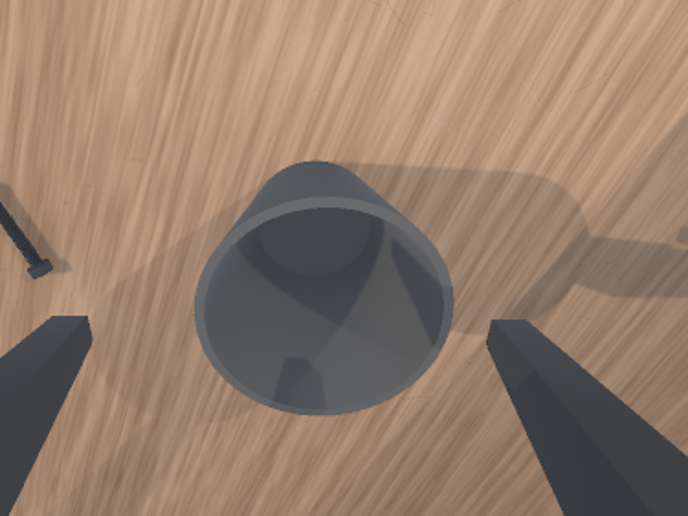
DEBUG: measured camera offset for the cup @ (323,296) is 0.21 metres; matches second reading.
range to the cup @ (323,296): 0.21 metres
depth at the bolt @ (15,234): 0.197 metres
